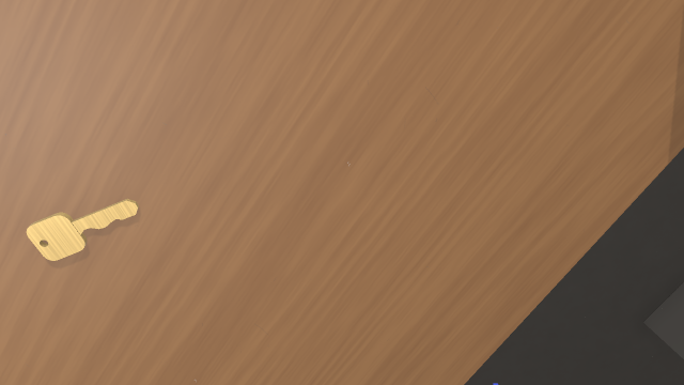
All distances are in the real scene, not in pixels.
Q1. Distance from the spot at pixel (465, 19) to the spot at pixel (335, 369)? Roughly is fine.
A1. 22 cm

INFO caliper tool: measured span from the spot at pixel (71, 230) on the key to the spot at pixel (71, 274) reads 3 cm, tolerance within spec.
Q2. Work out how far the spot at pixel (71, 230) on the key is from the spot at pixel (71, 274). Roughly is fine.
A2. 3 cm

